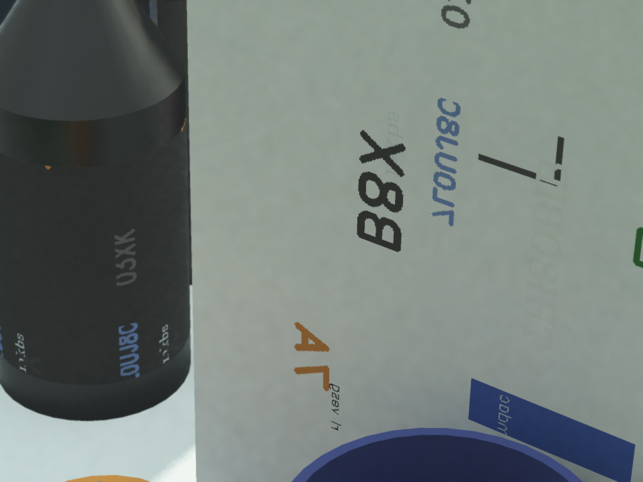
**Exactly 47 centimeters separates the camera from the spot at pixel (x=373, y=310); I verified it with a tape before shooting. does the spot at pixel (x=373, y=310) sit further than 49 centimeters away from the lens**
No.

